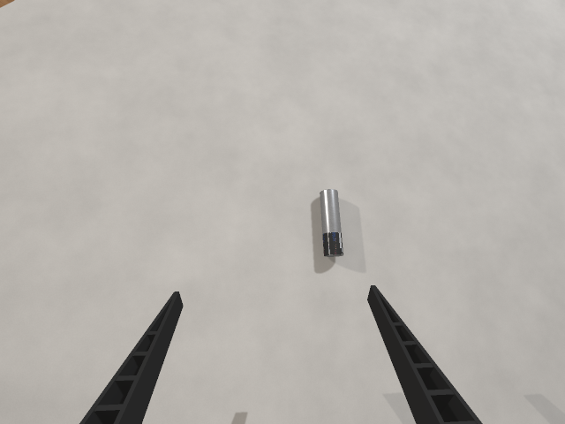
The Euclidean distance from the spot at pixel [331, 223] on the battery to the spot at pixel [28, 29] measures 0.392 m.
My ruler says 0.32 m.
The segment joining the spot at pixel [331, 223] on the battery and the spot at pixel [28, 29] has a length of 0.32 m.
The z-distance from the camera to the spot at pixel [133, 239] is 0.183 m.
